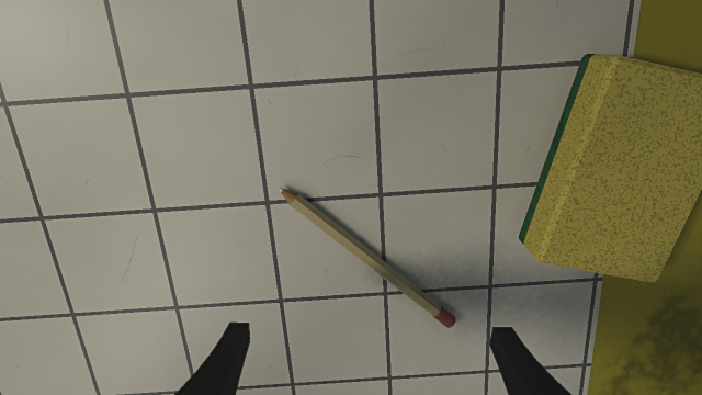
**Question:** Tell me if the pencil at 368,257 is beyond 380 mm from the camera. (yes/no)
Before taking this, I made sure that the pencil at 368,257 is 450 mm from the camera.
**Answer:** Yes.

